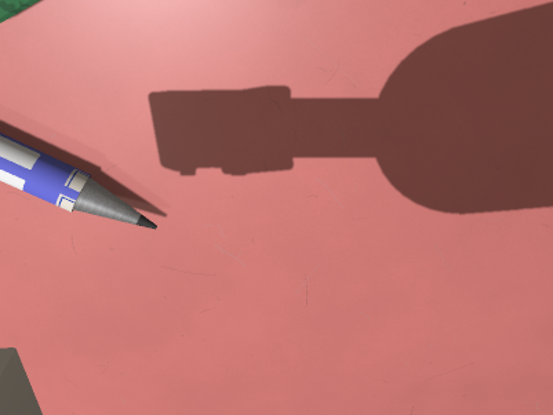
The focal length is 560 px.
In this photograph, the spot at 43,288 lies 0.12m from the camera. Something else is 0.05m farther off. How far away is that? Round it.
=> 0.17m
